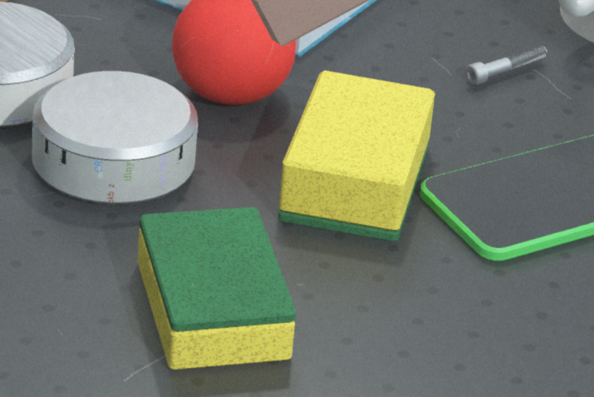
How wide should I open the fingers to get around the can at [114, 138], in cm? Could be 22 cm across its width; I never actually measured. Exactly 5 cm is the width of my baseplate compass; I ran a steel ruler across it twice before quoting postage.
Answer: 8 cm
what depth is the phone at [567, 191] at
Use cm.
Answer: 139 cm
